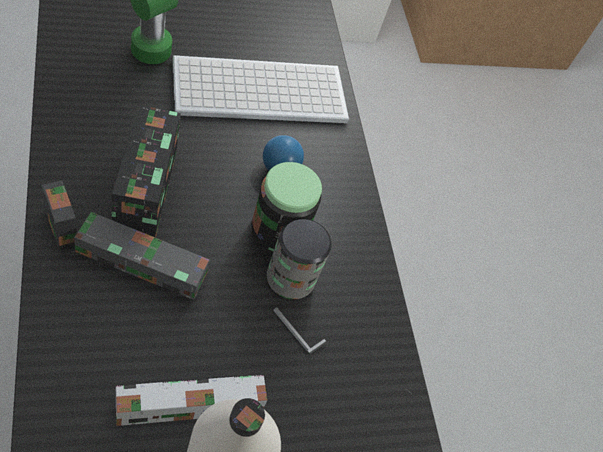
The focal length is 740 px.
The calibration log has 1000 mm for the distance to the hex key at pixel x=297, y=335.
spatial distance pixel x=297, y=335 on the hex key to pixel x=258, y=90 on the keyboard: 441 mm
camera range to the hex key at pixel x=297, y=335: 1000 mm
